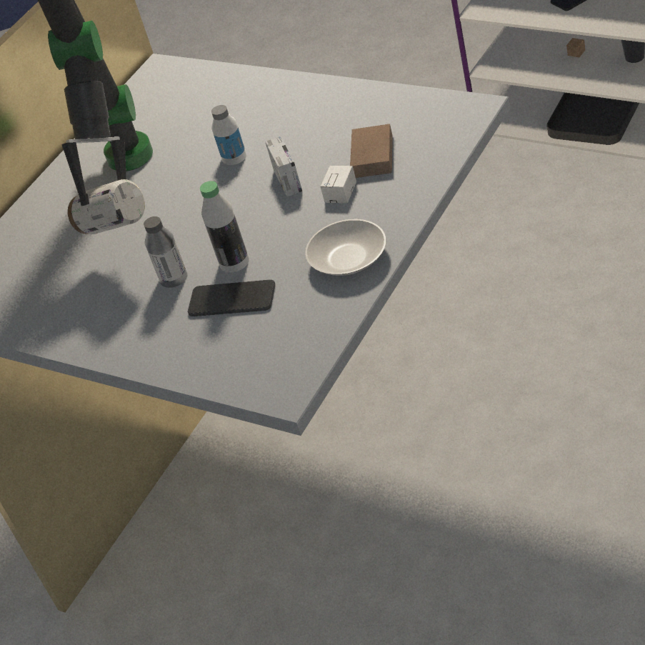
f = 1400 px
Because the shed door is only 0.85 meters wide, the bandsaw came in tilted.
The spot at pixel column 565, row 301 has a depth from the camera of 3.5 meters.
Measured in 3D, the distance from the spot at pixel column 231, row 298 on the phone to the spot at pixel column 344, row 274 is 0.2 meters.
